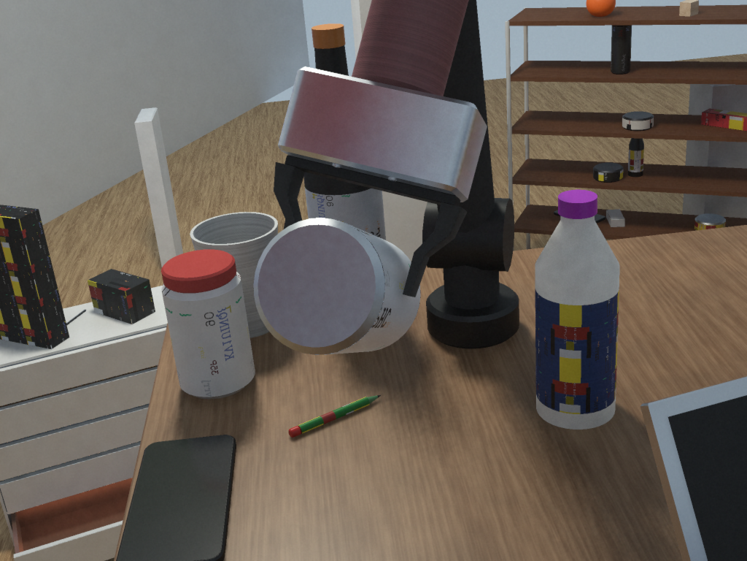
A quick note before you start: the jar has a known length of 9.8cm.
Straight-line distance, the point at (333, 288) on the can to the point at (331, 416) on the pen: 24.2cm.
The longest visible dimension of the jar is 9.8cm.
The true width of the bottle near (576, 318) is 4.6cm.
